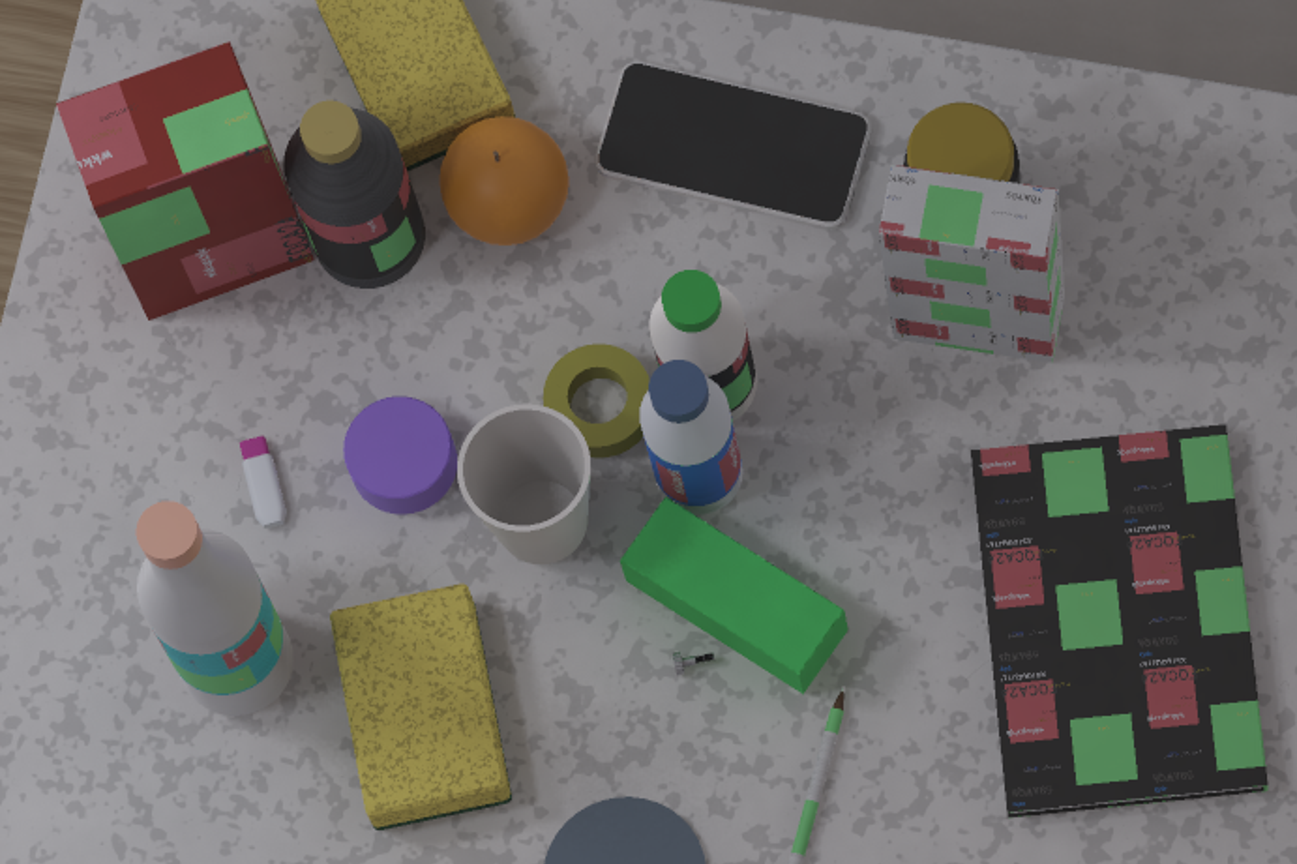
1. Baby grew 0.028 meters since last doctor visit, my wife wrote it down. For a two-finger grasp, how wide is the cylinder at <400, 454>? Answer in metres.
0.06 meters
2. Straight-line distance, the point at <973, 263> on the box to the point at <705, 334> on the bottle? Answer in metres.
0.14 meters
